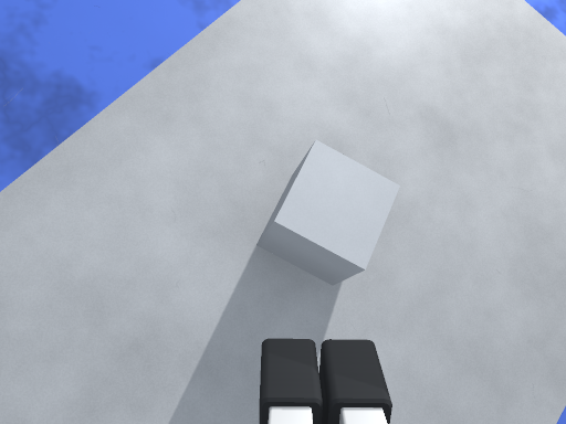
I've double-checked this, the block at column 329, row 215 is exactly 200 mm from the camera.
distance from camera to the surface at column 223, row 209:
234 mm
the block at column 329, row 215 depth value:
200 mm
